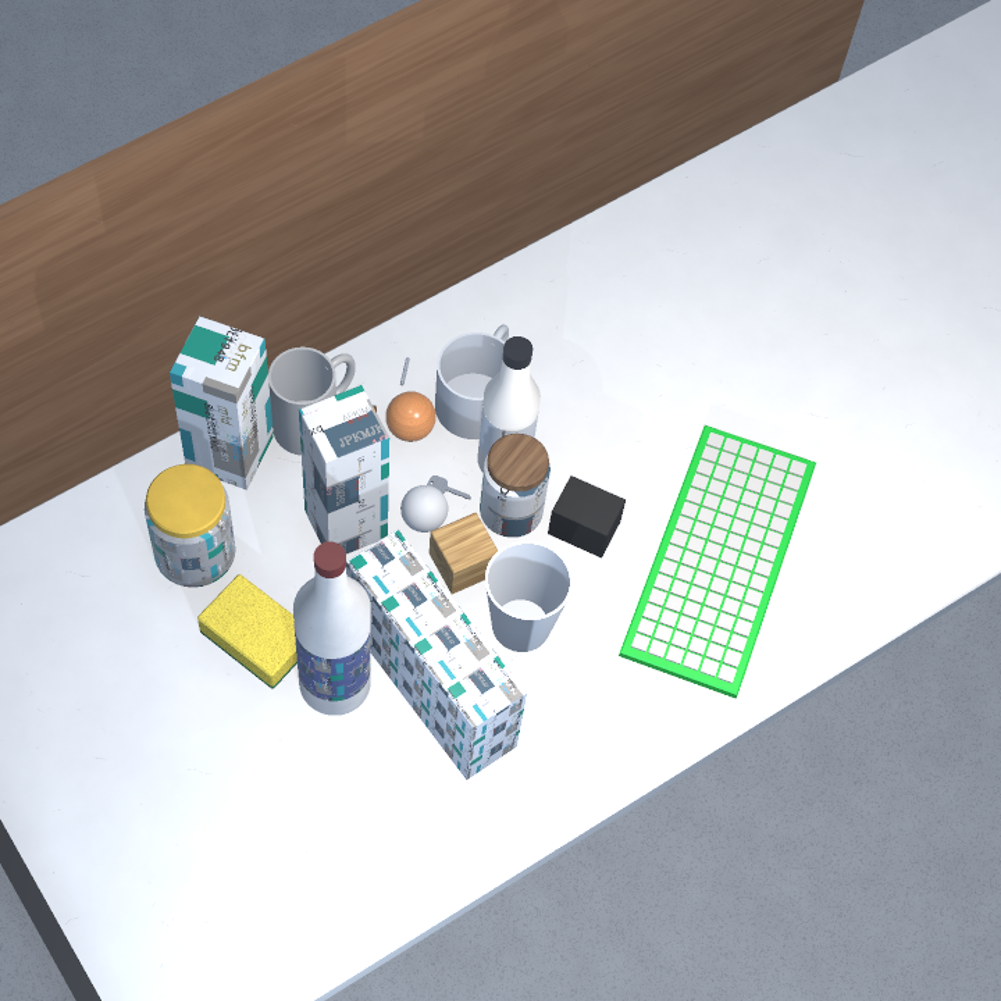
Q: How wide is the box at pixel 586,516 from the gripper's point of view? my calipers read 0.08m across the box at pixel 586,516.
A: 0.08m
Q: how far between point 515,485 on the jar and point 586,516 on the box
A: 0.12m
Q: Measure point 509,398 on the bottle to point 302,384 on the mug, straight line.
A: 0.32m
